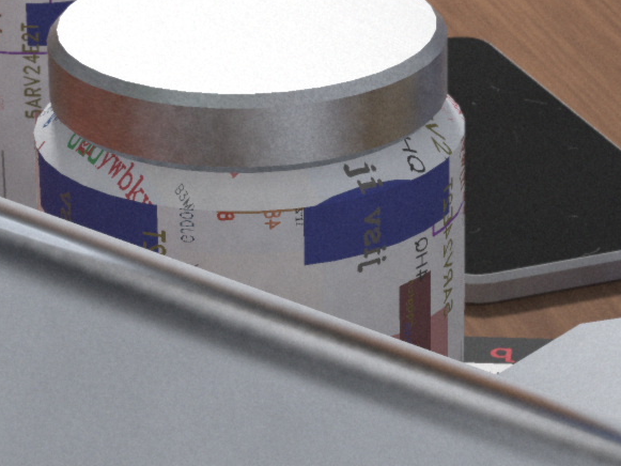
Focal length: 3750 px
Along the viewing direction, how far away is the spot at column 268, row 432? 48.3 cm
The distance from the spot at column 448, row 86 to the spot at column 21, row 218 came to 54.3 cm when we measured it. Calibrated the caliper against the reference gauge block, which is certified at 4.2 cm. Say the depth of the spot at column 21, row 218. 50.4 cm
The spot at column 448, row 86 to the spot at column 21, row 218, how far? 54.3 cm
